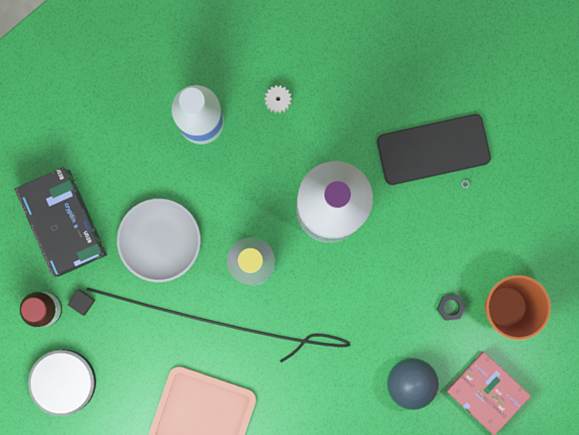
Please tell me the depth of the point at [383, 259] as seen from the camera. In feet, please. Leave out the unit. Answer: 7
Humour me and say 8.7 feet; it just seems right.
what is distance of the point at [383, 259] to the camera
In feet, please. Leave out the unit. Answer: 7
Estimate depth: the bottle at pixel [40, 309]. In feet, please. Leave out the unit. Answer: 6.7
